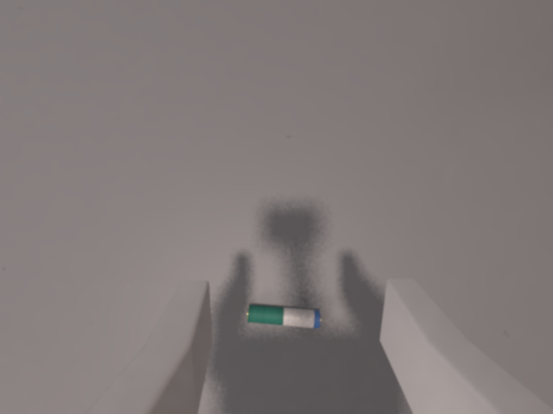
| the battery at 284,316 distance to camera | 215 millimeters |
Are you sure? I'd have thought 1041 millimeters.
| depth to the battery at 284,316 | 215 millimeters |
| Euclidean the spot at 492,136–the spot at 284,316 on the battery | 188 millimeters |
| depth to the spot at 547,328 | 227 millimeters |
